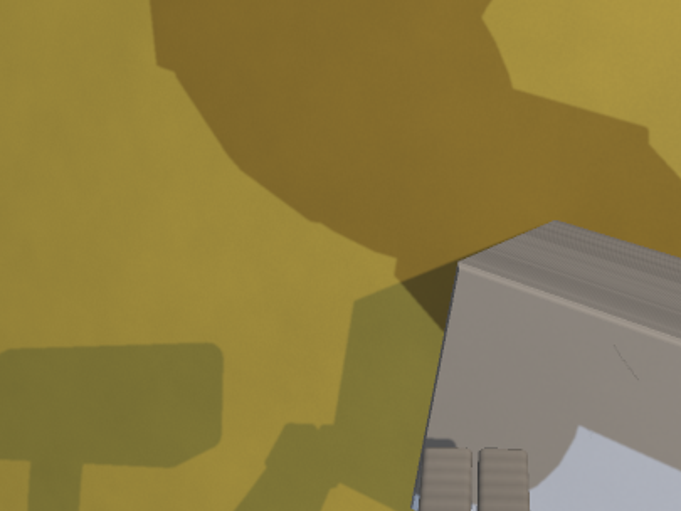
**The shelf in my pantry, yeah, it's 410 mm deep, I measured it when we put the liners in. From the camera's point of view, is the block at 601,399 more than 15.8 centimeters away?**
No

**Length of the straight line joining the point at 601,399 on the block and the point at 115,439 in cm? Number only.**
20.3

